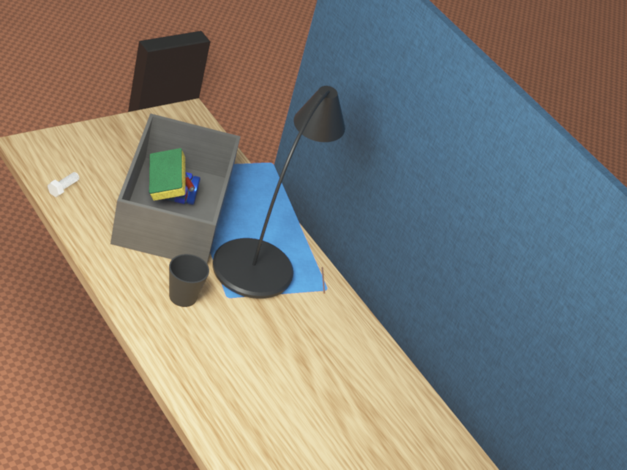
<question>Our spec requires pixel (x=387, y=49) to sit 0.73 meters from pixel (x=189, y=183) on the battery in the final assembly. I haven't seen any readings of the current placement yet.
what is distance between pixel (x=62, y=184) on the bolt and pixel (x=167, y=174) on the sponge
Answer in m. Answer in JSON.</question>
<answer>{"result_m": 0.23}</answer>
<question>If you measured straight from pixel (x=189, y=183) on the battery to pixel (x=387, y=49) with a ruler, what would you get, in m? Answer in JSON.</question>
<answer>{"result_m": 0.56}</answer>
